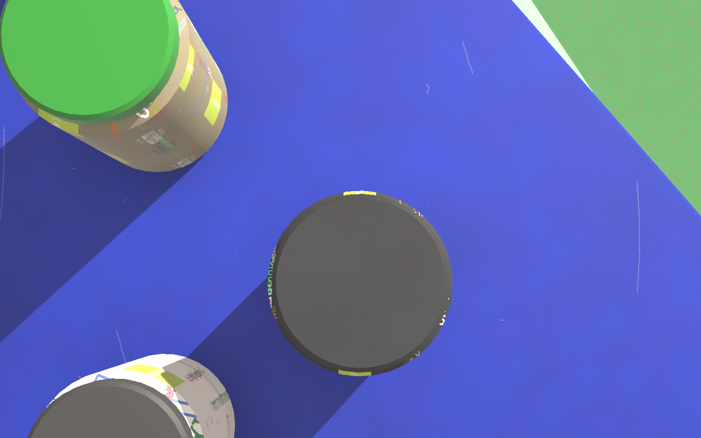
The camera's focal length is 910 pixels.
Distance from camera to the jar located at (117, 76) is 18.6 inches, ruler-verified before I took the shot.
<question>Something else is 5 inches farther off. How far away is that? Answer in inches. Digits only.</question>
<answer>23.6</answer>
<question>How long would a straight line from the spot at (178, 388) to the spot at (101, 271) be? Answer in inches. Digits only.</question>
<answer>6.4</answer>
